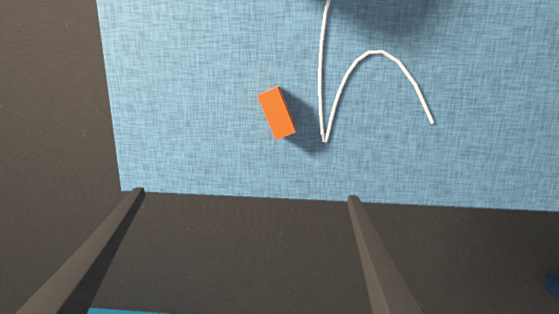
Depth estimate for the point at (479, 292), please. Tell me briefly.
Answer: I'd estimate 1292mm.
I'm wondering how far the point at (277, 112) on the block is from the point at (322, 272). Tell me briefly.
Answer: approx 1173mm
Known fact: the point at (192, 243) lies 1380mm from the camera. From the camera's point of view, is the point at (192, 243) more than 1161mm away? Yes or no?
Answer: Yes
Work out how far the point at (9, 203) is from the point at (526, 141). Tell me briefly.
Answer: I get 1846mm.
